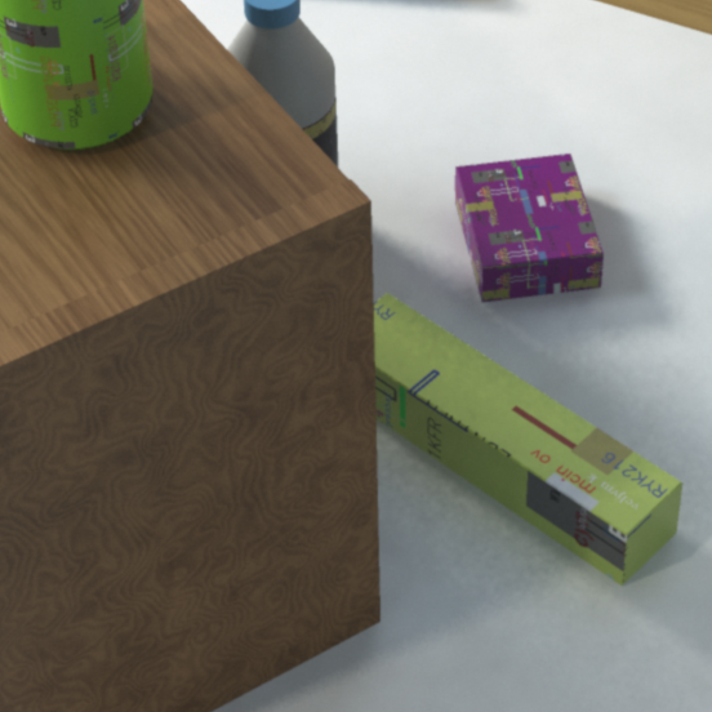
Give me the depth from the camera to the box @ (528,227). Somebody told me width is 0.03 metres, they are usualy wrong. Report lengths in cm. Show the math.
Actual size ≈ 7.2 cm
Edges: (465, 235), (590, 219)
Size in the image = √((590 - 465)² + (235 - 219)²) = 126 px
Focal length ≈ 2250 px
Distance = focal length × actual size / size in the image = 2250 × 7.2 / 126 = 128.6 cm
